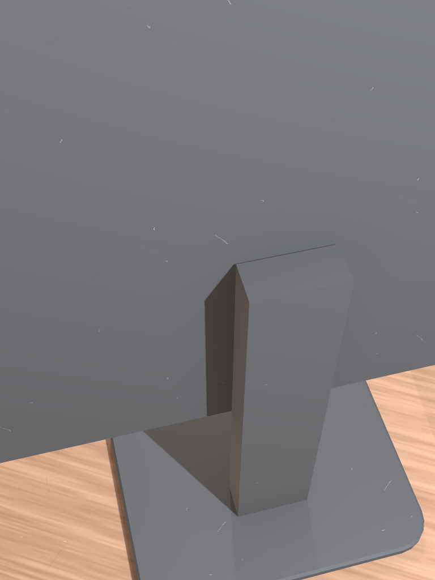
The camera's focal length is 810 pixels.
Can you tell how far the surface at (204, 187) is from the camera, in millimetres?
366
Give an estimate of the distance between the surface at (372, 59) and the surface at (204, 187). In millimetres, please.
91
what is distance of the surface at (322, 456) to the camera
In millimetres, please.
642
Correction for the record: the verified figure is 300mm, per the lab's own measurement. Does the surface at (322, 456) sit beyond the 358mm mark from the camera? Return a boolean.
False
